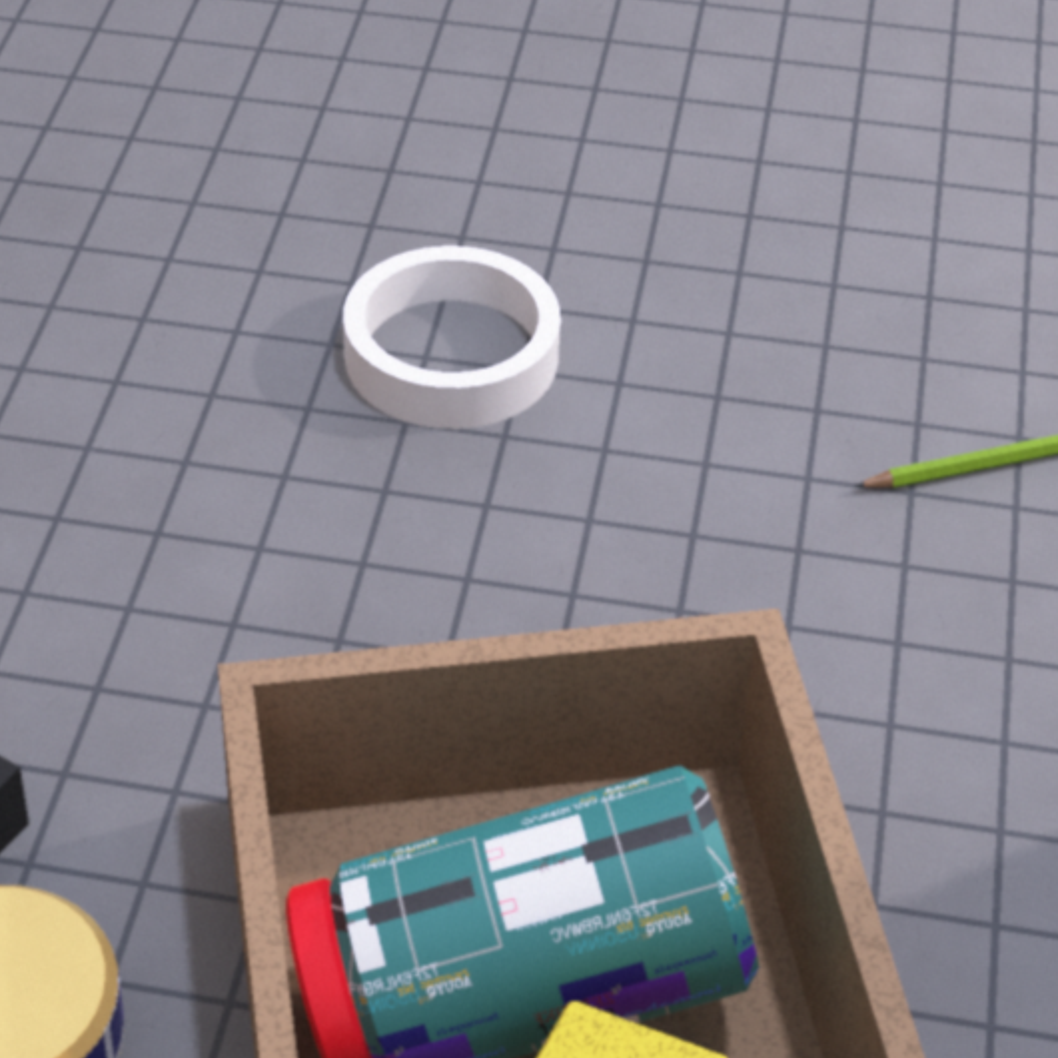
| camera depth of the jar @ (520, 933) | 812mm |
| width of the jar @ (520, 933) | 69mm |
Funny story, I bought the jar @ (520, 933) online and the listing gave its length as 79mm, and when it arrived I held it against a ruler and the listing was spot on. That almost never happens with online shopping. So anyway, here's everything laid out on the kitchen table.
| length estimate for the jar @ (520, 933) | 79mm |
